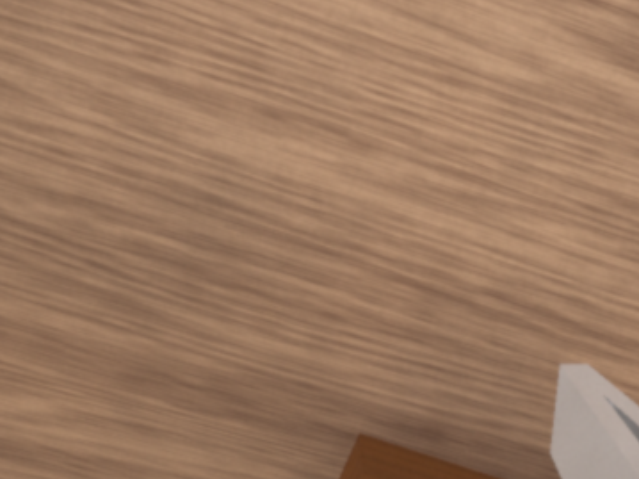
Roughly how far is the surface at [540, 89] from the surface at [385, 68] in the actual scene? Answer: around 34 mm
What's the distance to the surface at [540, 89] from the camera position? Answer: around 144 mm
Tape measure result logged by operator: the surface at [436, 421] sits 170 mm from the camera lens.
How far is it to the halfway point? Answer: 85 mm
